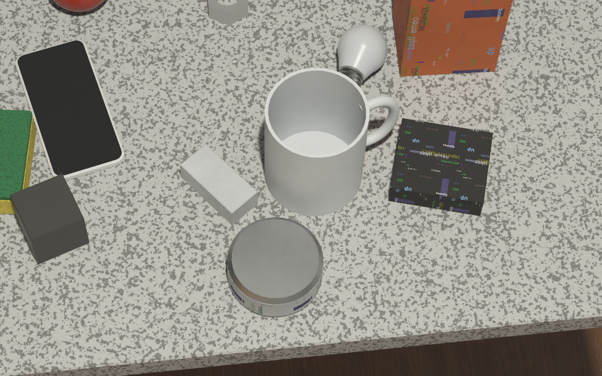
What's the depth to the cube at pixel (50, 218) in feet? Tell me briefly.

4.3 feet or so.

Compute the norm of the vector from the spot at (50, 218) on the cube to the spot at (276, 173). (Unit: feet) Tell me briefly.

Just about 0.7 feet.

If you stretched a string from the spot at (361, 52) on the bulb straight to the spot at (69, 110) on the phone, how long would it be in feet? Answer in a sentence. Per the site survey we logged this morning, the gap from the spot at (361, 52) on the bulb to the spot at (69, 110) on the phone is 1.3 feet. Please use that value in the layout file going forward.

No need to estimate: it's 1.3 feet.

